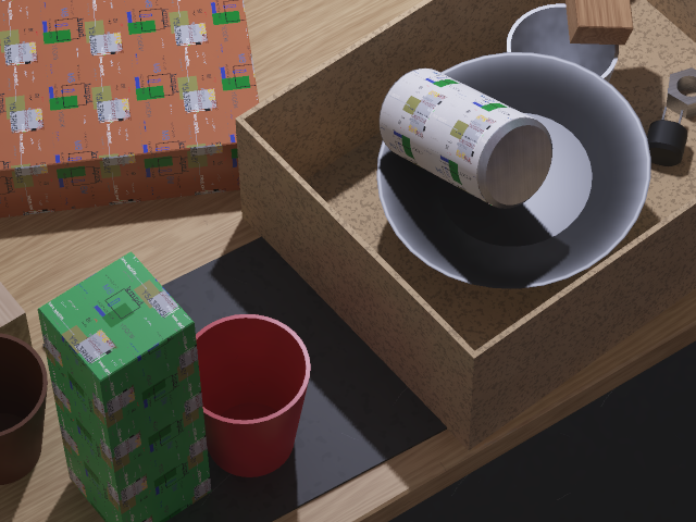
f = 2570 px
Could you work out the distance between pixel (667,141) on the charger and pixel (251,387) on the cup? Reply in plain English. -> Approximately 1.2ft.
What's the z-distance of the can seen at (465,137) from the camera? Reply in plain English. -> About 5.8ft.
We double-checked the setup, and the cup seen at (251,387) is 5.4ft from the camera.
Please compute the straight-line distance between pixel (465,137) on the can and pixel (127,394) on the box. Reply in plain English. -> It comes to 0.9ft.
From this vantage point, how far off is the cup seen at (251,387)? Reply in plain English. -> The depth is 5.4ft.
